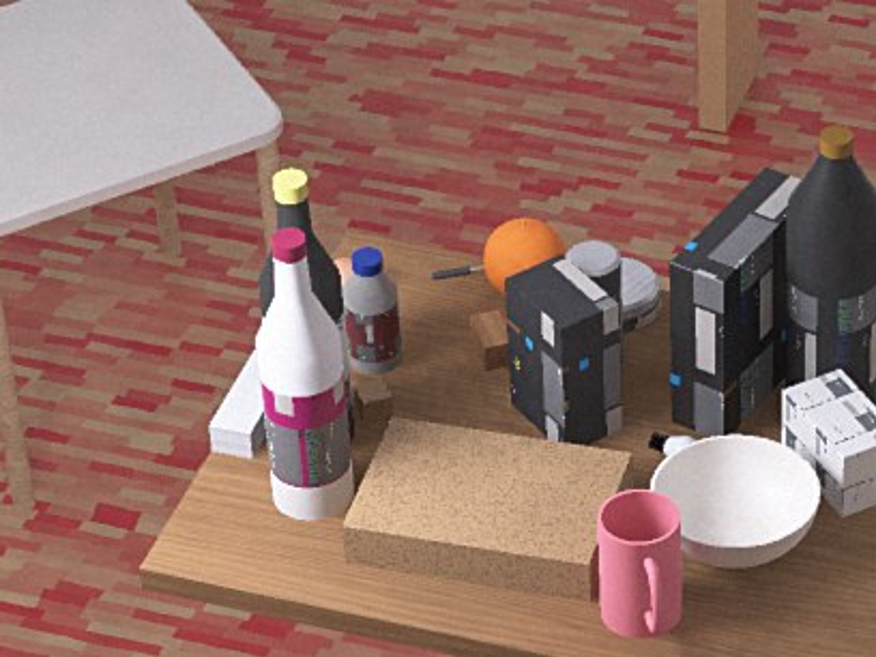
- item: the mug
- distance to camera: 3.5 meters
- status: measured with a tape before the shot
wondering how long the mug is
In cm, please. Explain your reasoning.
Distance from the camera: about 350.0 cm (your figure)
Edges: (637, 490), (642, 636)
Size in pixels = sqrt((642 - 637)^2 + (636 - 490)^2) = 146 px
Focal length: about 3890 px
Physical size = distance from the camera * size in pixels / focal length = 350.0 * 146 / 3890 = 13.1 cm
